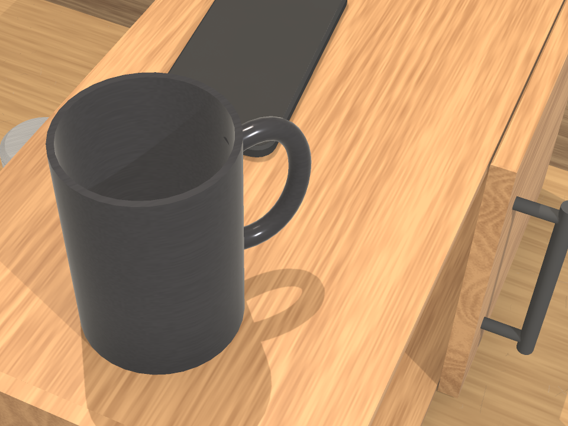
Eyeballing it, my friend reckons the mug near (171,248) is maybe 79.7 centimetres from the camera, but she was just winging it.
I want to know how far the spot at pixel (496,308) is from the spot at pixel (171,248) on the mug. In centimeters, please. I get 41 centimetres.
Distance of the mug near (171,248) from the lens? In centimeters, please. 39 centimetres.
